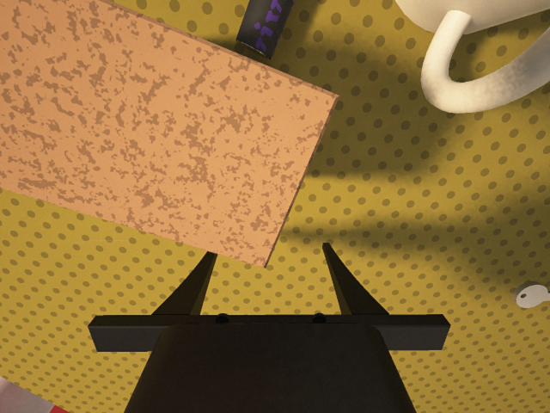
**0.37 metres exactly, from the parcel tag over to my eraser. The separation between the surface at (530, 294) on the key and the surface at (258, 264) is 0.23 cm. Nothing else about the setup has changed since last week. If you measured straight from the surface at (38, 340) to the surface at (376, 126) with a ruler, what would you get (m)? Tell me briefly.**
Looks like 0.3 metres.

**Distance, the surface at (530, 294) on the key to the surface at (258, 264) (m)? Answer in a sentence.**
About 0.227 metres, going by the photo. Is 0.23 cm a typo?

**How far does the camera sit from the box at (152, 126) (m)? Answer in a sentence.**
I'd estimate 0.058 metres.

